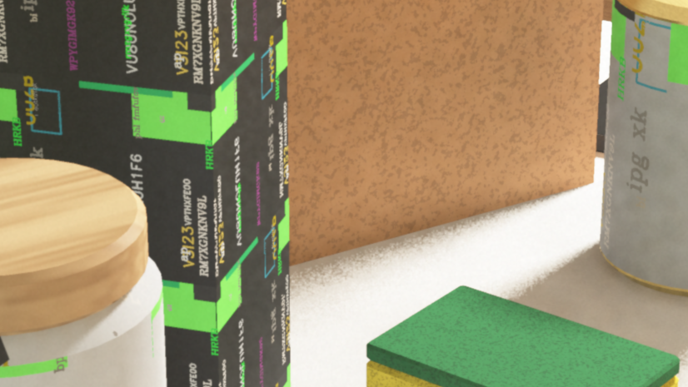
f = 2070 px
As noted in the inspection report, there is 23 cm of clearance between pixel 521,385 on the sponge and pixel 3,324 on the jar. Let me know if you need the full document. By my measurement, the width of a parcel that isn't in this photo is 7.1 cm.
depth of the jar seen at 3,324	45.9 cm
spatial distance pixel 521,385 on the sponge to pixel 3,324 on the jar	23 cm
